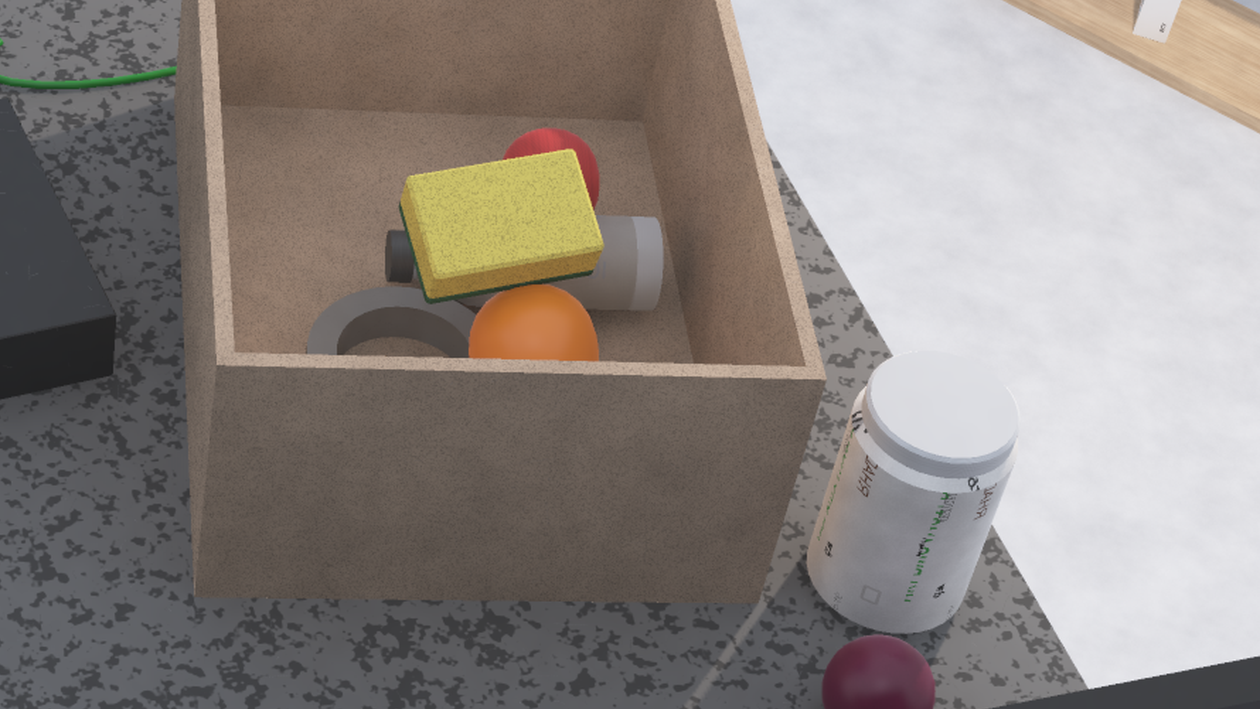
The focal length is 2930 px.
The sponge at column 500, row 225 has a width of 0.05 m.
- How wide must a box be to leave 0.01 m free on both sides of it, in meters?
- 0.07 m
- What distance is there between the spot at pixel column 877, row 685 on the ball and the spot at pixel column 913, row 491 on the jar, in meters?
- 0.07 m
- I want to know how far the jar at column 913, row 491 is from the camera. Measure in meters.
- 1.08 m
